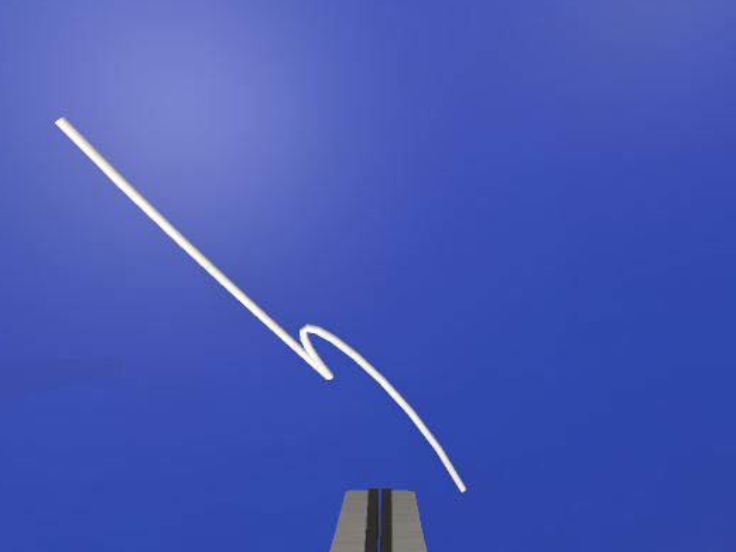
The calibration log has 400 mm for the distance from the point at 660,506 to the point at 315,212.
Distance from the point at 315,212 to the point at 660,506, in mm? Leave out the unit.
400
